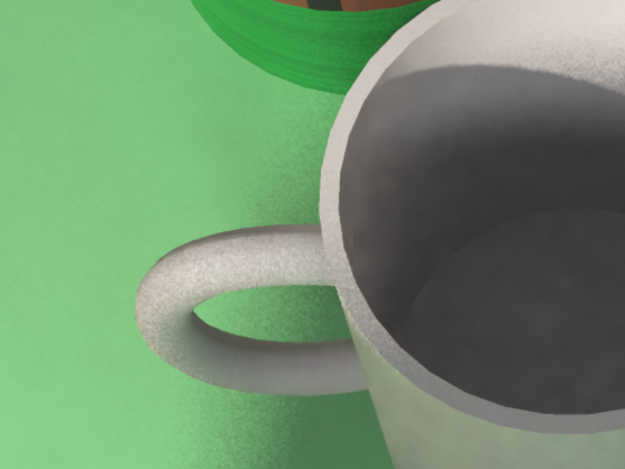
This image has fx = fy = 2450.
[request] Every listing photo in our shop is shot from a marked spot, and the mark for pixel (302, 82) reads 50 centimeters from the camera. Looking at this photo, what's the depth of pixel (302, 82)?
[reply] 50 centimeters.
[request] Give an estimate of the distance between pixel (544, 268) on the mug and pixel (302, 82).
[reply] Approximately 6 centimeters.
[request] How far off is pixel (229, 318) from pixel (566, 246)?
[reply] Approximately 7 centimeters.
